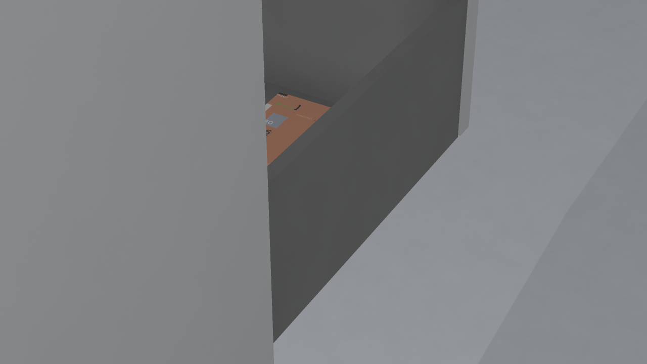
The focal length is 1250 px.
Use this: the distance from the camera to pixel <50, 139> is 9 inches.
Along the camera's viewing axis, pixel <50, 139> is 9 inches out.
